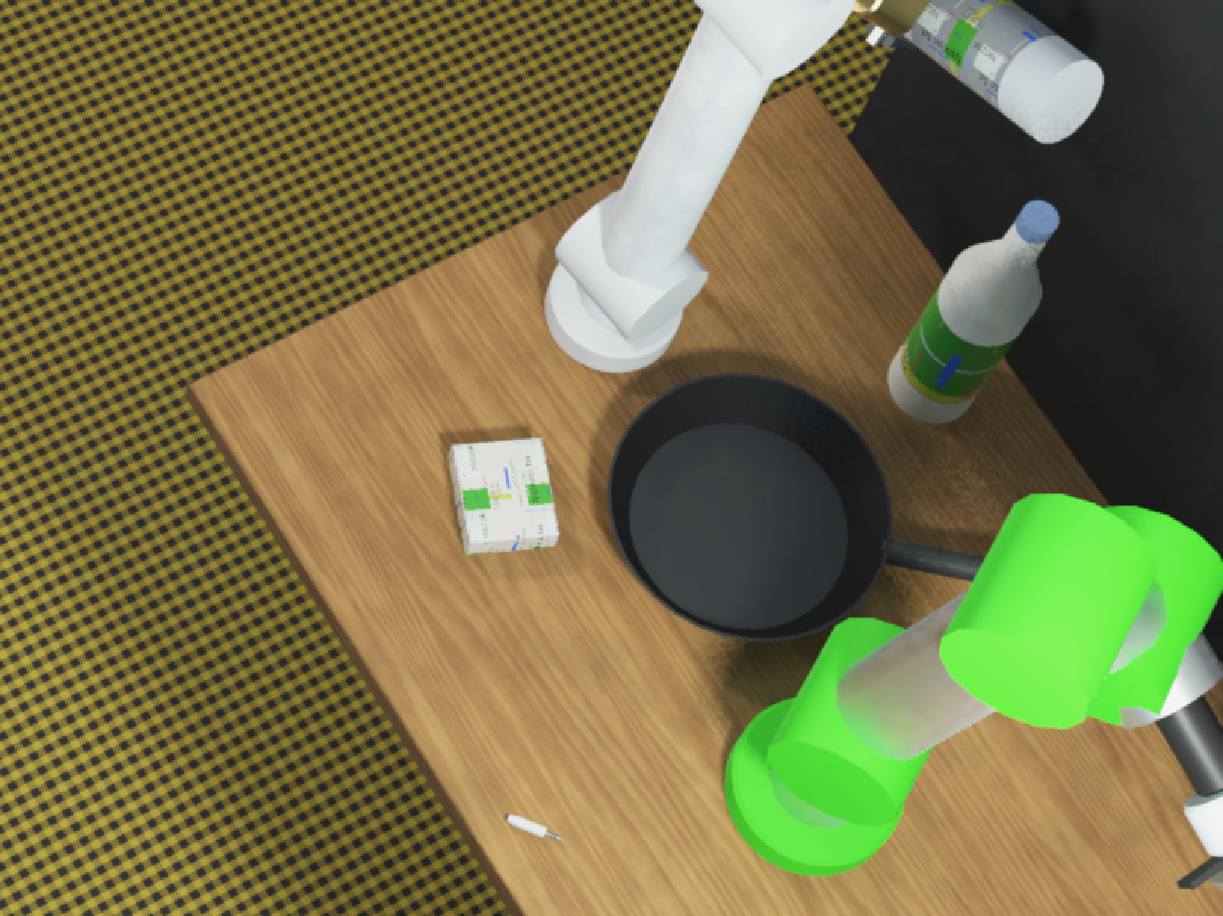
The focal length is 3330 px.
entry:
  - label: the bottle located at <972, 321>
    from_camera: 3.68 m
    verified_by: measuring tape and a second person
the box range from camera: 3.73 m.
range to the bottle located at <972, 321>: 3.68 m.
